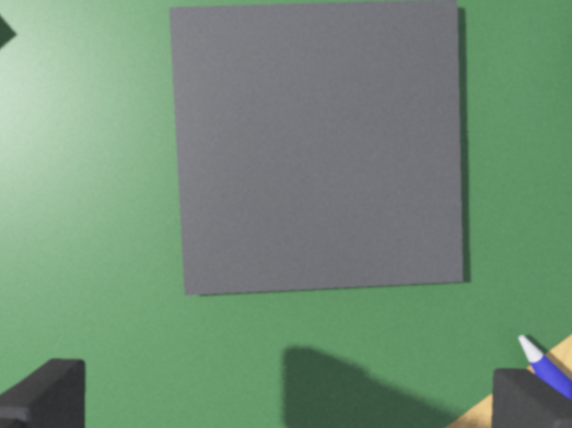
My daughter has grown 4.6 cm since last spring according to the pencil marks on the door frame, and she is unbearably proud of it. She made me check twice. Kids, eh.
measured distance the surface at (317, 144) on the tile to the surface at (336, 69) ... 2.4 cm
